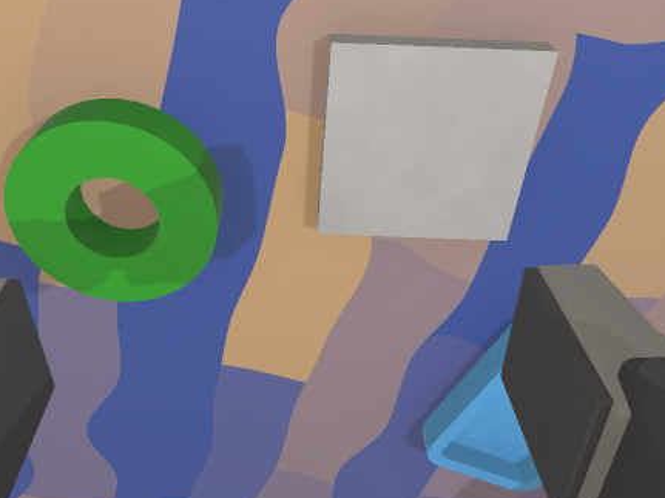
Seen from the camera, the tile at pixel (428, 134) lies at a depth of 20.7 cm.
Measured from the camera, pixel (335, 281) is 25.1 cm away.
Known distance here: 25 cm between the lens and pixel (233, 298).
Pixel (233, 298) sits 25 cm from the camera.
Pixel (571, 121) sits 21.4 cm from the camera.
